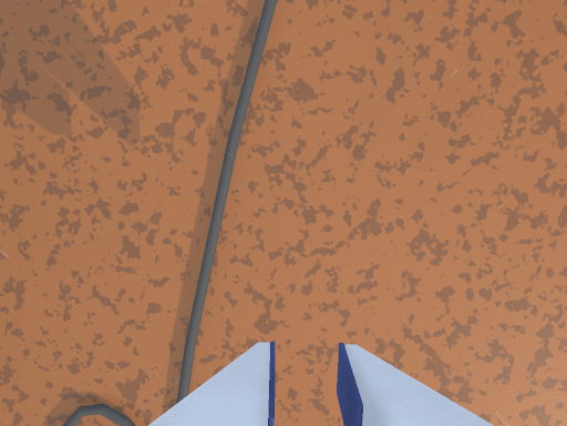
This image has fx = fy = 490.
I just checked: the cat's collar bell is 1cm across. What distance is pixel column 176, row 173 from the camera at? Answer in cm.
17.3cm.
